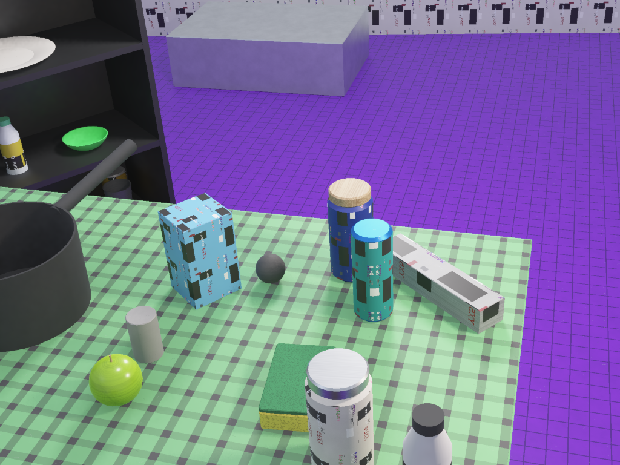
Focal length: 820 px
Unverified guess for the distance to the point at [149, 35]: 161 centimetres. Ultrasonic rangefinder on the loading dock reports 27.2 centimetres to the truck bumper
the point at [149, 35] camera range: 466.6 centimetres.
